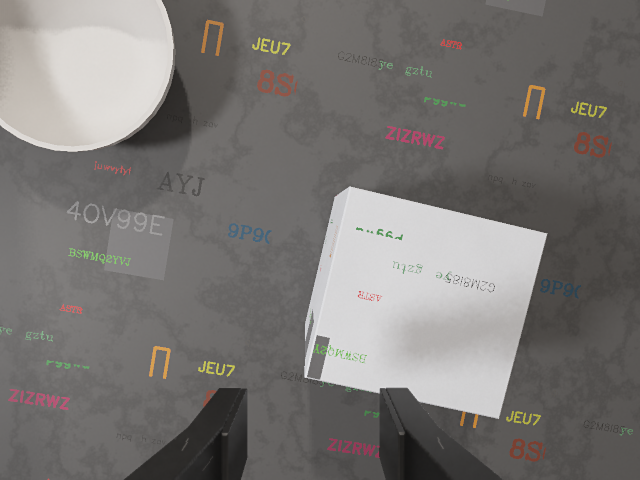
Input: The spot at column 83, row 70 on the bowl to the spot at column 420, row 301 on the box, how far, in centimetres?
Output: 25.4
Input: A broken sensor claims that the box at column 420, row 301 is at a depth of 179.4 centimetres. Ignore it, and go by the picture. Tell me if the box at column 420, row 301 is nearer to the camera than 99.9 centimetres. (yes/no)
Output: yes
